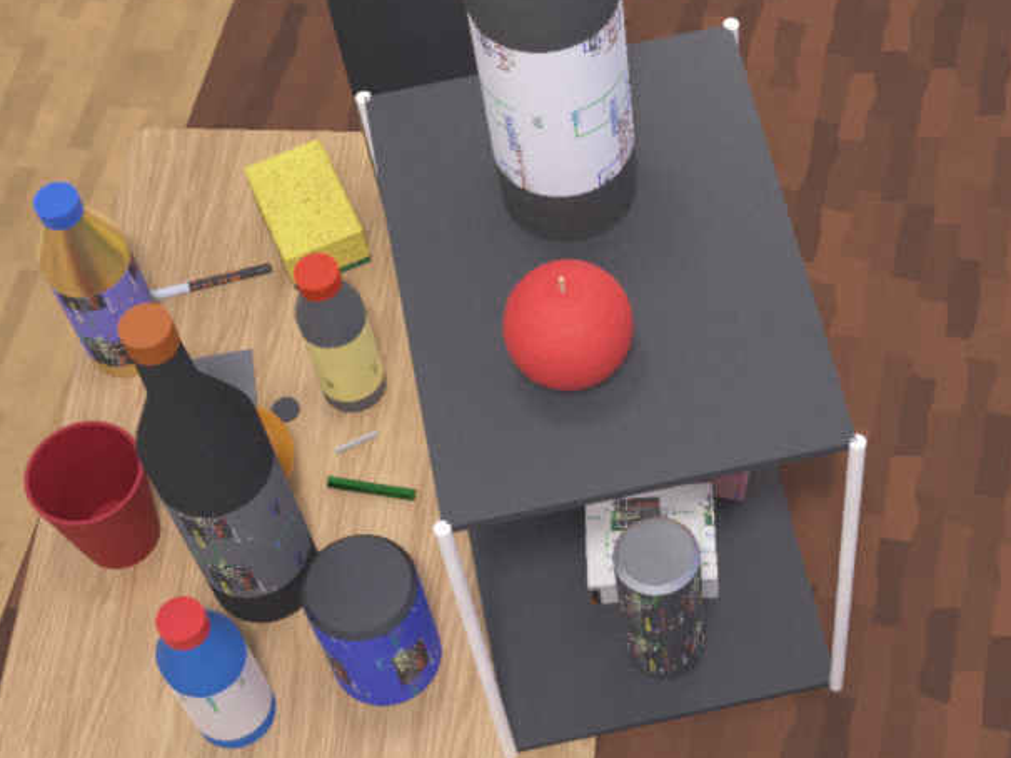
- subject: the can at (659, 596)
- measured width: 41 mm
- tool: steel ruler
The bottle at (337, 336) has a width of 37 mm.
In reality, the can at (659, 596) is 41 mm wide.
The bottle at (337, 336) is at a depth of 1087 mm.
